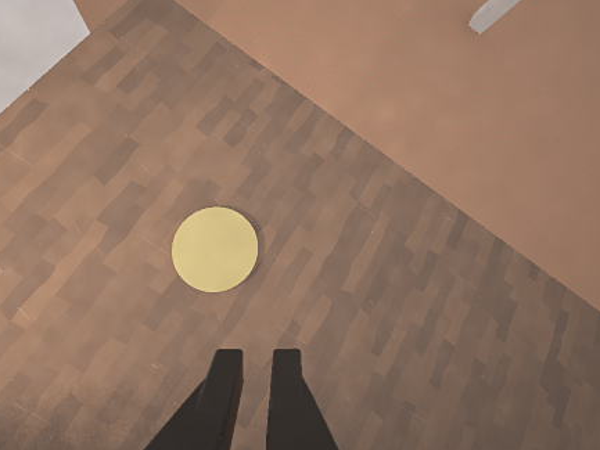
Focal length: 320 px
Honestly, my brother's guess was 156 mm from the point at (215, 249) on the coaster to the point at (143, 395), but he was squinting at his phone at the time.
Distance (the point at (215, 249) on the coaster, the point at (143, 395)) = 161 mm
